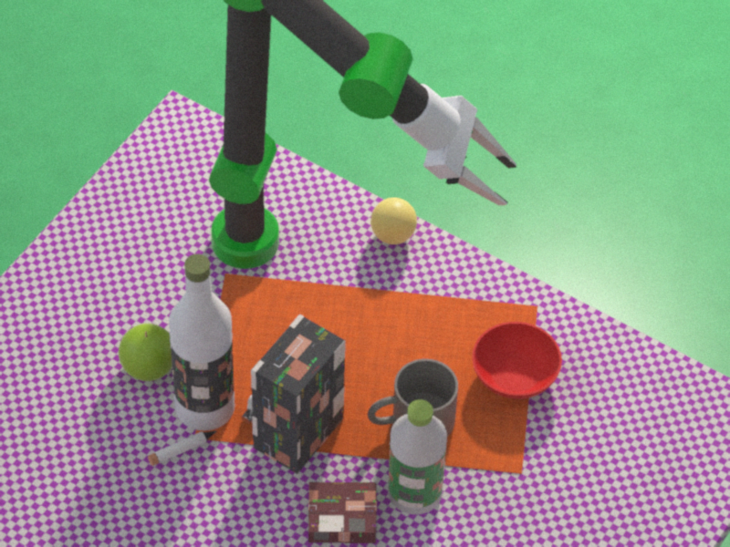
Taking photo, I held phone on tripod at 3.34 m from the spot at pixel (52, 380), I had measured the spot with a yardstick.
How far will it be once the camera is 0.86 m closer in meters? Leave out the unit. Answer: 2.48
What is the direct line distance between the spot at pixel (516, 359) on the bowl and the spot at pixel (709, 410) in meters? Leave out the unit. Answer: 0.26
